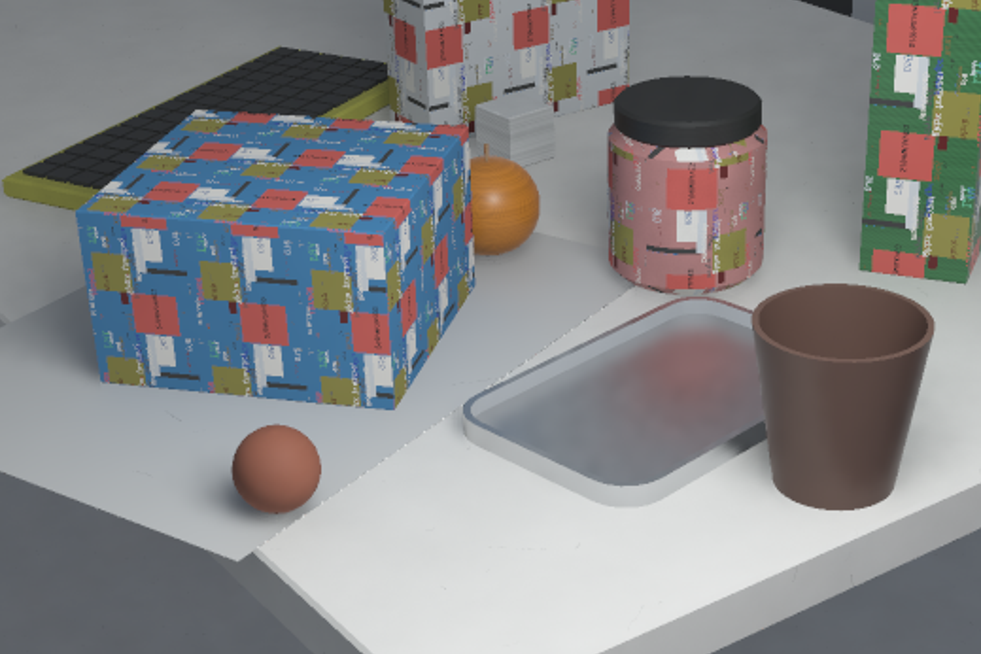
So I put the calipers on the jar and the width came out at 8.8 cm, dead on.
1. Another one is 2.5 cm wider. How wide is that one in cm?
11.3
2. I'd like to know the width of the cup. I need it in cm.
7
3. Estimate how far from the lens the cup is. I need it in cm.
83.5
